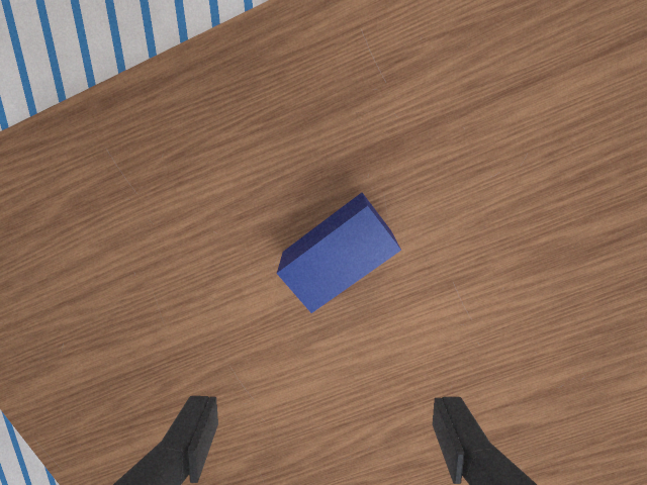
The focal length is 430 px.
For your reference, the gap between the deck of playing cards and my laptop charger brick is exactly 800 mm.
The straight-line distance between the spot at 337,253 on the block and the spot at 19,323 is 229 mm.
